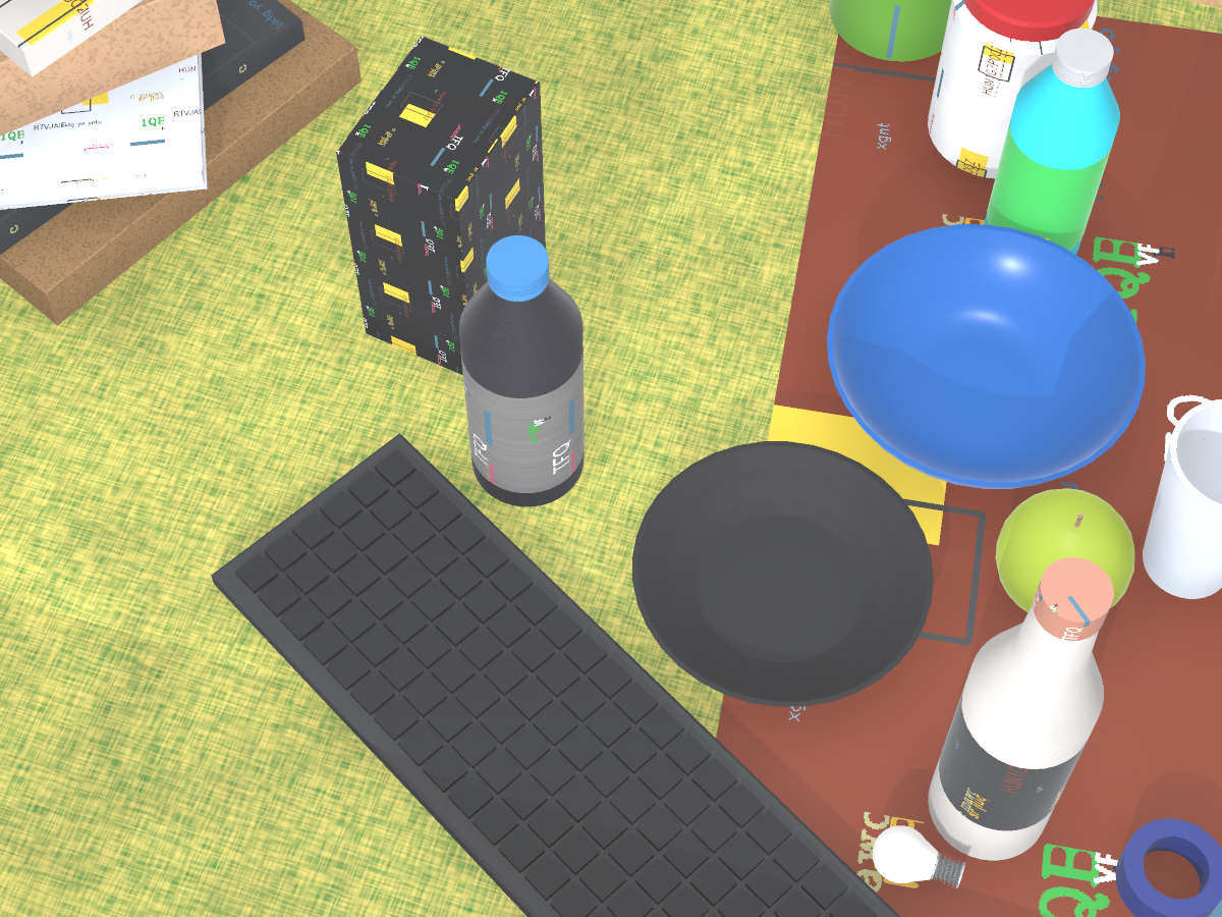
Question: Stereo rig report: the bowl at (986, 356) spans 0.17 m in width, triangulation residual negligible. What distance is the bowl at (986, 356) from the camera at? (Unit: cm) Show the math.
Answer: True size ~ 17.0 cm (given)
Opposite edges: (828, 356), (1144, 356)
Size in pixels = 1144 - 828 = 316 px
Focal length ~ 2100 px
Distance = focal length * true size / size in pixels = 2100 * 17.0 / 316 = 113.0 cm
